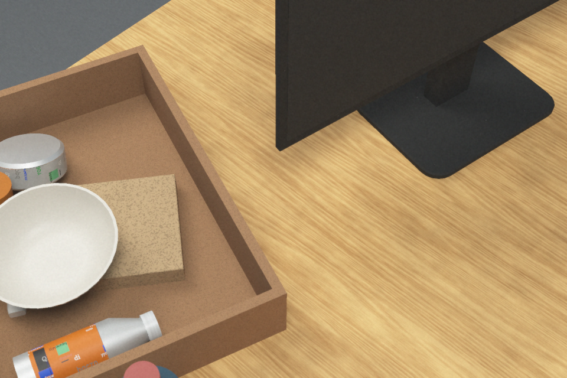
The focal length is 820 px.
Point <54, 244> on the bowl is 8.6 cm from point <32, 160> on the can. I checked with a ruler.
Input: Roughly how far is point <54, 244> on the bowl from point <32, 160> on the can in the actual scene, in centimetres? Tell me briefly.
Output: The answer is 8.6 cm.
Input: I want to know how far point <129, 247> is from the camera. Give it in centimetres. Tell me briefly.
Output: 72.3 cm.
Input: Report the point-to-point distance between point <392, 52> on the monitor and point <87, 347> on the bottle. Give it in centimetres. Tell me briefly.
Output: It comes to 35.3 cm.
